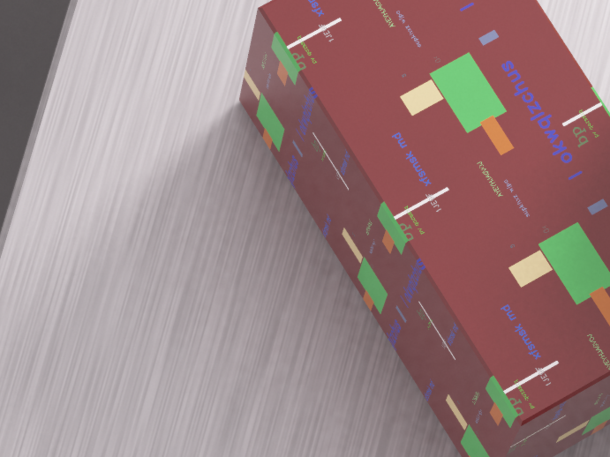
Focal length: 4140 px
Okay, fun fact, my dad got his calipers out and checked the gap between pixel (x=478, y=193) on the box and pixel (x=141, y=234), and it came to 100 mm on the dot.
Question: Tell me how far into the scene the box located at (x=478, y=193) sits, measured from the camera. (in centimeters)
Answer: About 95.6 cm.

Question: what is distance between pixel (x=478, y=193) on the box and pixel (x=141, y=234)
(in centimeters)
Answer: 10 cm.

